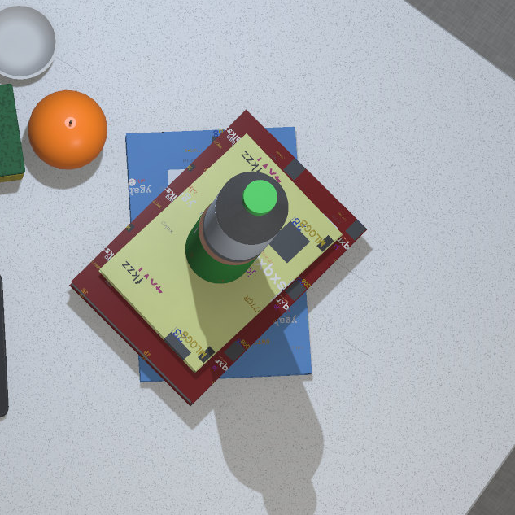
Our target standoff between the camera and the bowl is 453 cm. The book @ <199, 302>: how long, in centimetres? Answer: 20 cm
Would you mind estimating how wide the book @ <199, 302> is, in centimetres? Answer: 13 cm
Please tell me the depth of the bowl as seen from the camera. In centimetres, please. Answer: 367 cm
